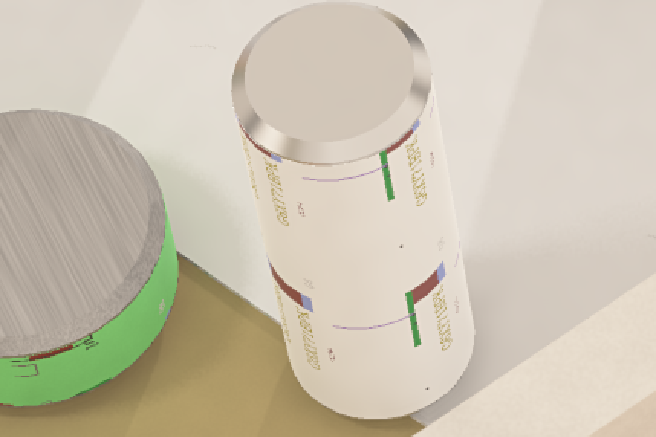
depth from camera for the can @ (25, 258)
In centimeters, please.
The range from the camera to the can @ (25, 258) is 143 cm.

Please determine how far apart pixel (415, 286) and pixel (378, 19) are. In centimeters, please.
Between pixel (415, 286) and pixel (378, 19), the distance is 8 cm.

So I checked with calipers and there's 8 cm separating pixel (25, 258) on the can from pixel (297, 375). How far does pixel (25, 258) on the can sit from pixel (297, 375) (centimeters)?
Measured in 3D, the distance from pixel (25, 258) on the can to pixel (297, 375) is 8 cm.

